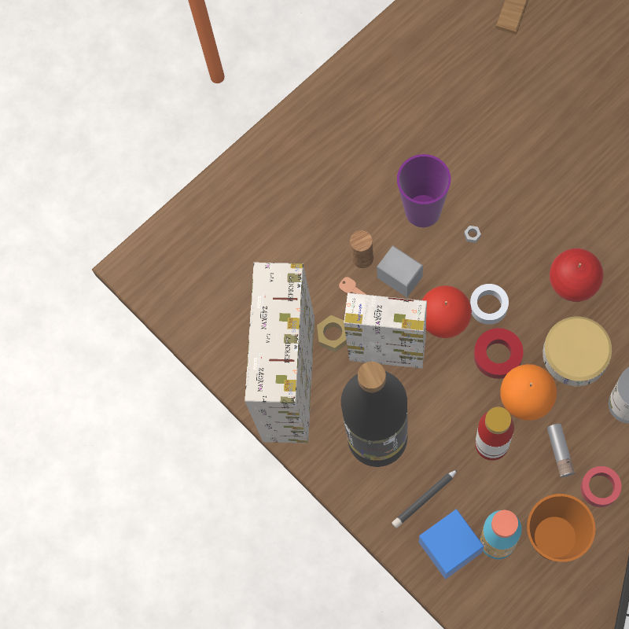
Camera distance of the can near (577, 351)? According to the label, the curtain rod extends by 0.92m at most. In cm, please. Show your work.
Actual size ~ 8.6 cm
Edges: (542, 351), (611, 351)
Size in the image = 611 - 542 = 69 px
Focal length ~ 1430 px
Distance = focal length * actual size / size in the image = 1430 * 8.6 / 69 = 178.2 cm
